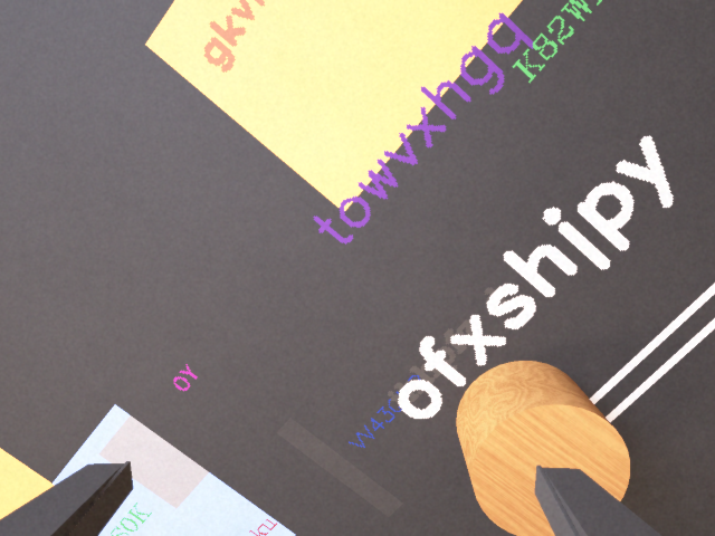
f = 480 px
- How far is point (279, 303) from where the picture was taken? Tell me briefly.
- Point (279, 303) sits 185 millimeters from the camera.
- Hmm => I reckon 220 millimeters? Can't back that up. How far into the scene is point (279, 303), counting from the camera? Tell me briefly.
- Point (279, 303) sits 185 millimeters from the camera.
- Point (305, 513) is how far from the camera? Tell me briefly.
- Along the camera's viewing axis, point (305, 513) is 206 millimeters out.
